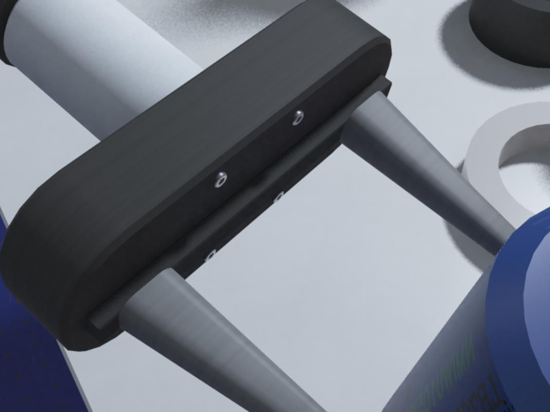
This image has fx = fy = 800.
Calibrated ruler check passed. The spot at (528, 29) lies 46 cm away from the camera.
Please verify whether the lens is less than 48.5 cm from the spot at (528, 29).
yes

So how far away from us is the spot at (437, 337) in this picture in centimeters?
18.5

